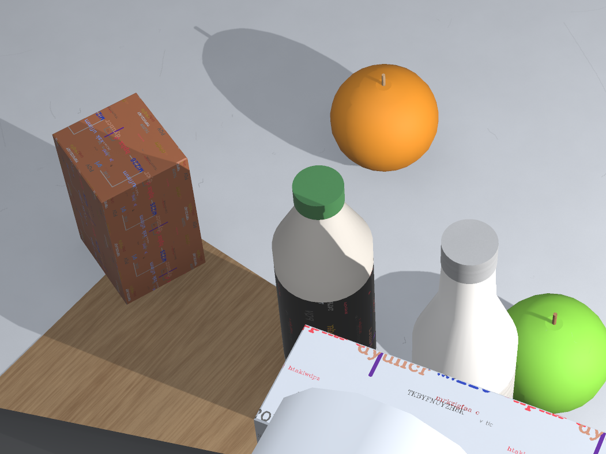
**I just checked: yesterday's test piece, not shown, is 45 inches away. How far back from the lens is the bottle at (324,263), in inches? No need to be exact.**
Roughly 38 inches.

